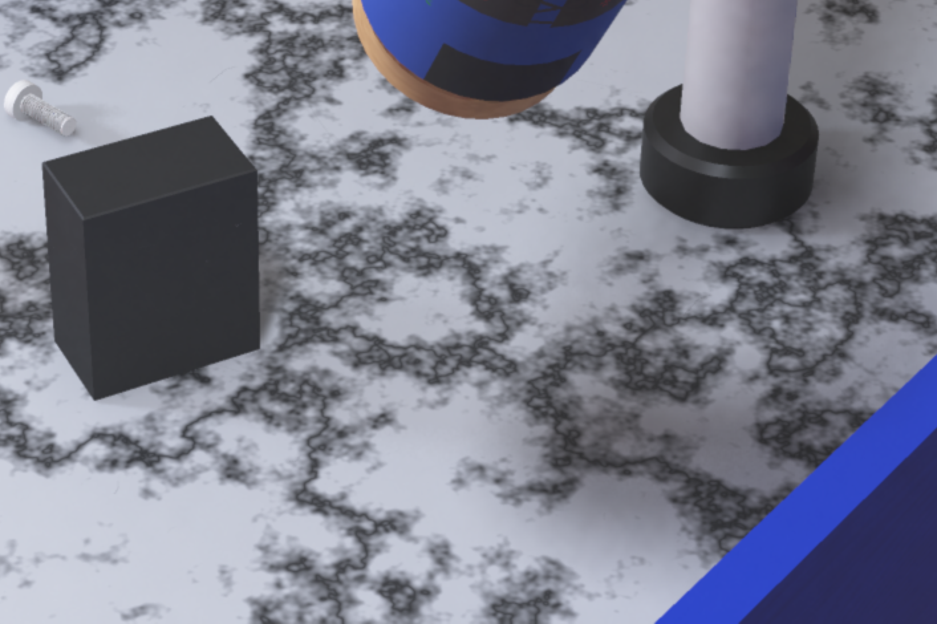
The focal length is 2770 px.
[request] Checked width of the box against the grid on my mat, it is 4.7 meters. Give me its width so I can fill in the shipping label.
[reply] Roughly 0.09 meters. The 4.7 meters figure must have the wrong number or unit.
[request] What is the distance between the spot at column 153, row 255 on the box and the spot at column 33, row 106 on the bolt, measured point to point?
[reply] 0.205 meters
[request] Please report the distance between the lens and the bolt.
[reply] 1.308 meters
